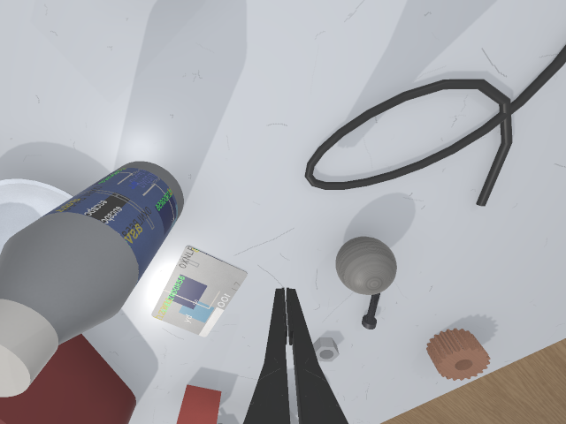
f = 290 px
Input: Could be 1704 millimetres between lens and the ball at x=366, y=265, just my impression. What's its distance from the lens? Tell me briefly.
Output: About 185 millimetres from the camera.
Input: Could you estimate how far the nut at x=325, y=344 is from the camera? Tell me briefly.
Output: Looks like 255 millimetres.
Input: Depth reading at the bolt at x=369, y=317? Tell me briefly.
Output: Maybe 243 millimetres.
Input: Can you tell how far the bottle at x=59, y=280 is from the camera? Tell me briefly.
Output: Close to 95 millimetres.
